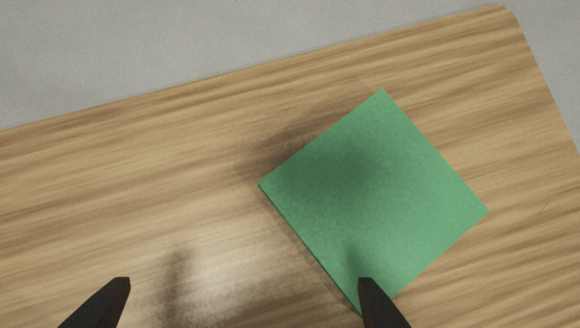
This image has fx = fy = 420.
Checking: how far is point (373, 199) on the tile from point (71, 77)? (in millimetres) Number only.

145

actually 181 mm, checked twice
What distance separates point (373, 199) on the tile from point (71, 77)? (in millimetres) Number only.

181

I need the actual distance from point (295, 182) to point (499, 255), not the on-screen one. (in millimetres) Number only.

118

